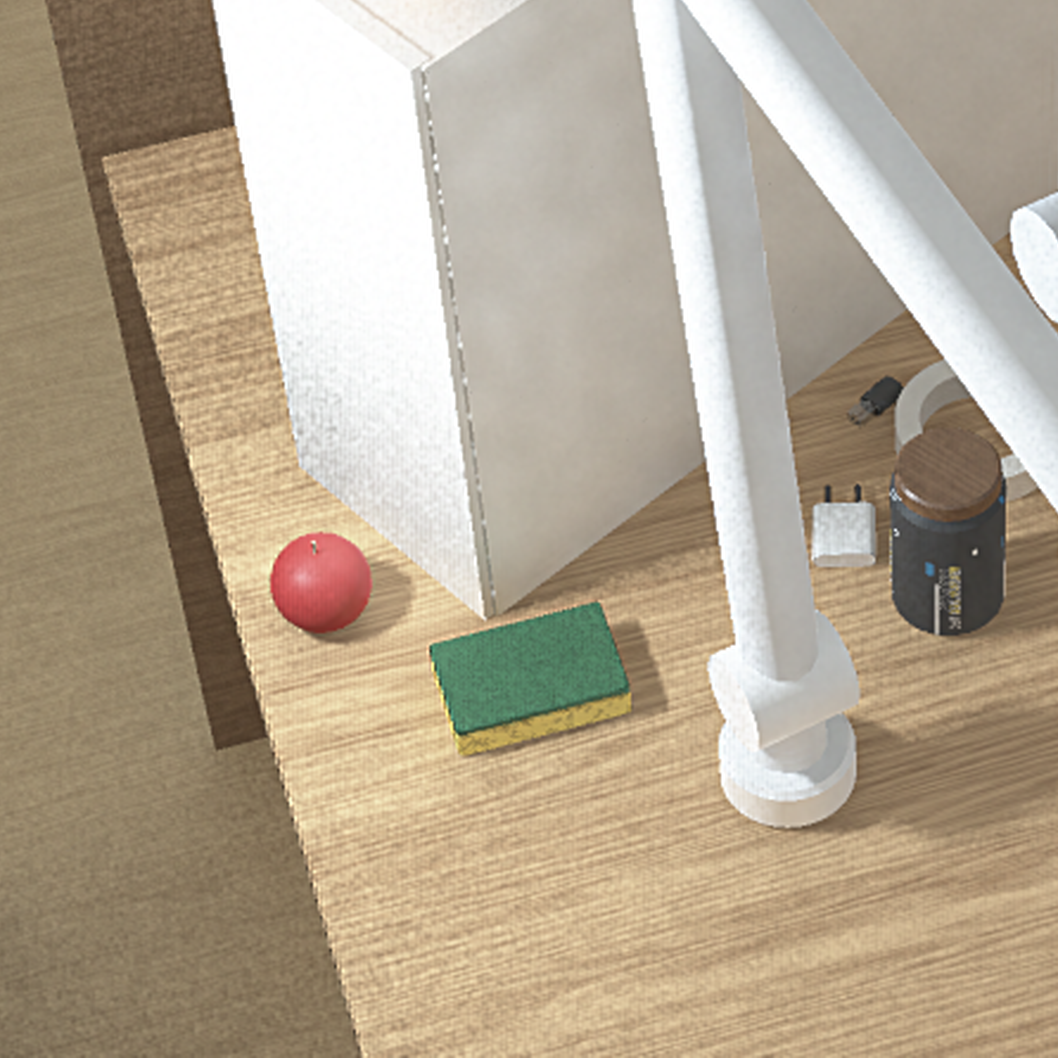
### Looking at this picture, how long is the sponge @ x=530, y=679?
I'd put the sponge @ x=530, y=679 at 0.4 ft.

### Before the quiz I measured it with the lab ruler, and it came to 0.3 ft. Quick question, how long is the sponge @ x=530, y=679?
It's 0.3 ft long.

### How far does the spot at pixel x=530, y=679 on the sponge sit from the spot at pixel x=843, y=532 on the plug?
0.6 ft

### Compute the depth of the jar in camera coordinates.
6.8 ft from the camera.

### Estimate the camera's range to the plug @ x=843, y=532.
7.1 ft.

